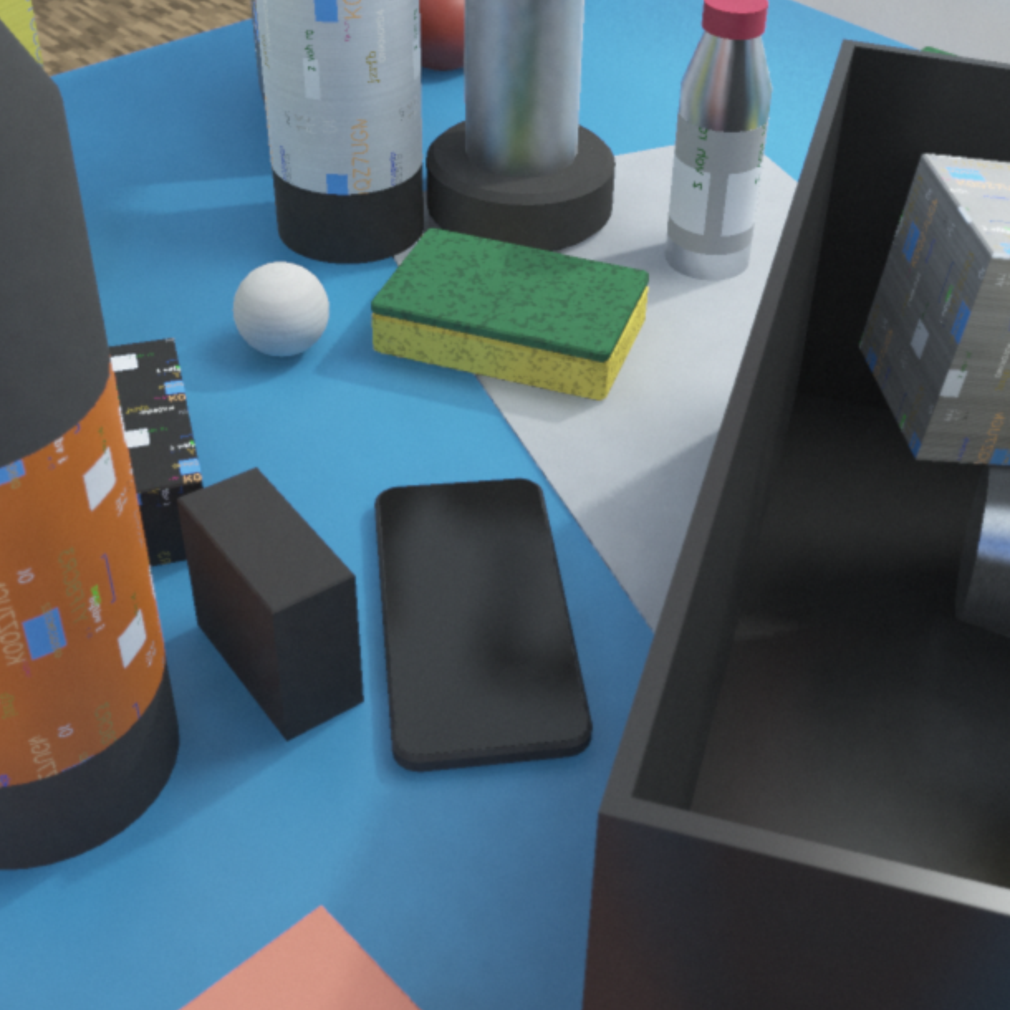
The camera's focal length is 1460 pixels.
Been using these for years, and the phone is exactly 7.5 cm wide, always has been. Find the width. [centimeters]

7.5 centimetres

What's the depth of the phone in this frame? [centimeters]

59.4 centimetres

